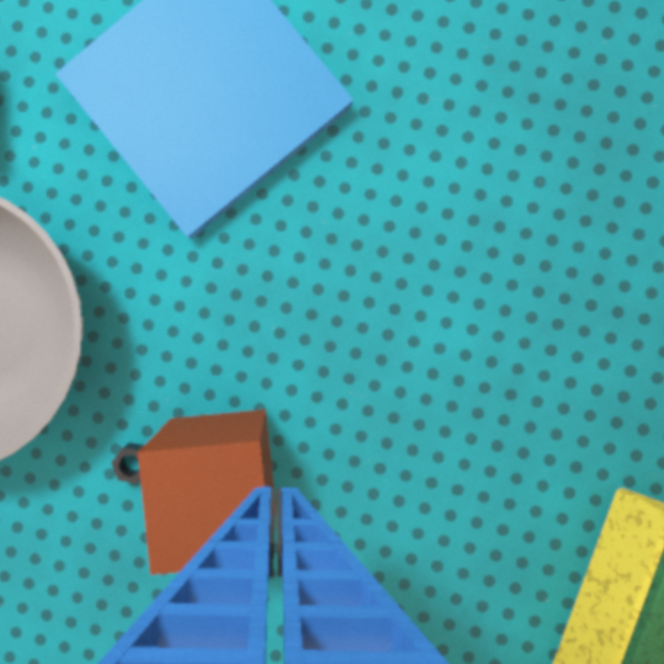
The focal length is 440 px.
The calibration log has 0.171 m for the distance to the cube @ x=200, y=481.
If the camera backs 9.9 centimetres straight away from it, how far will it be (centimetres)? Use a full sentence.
It works out to 27 centimetres.
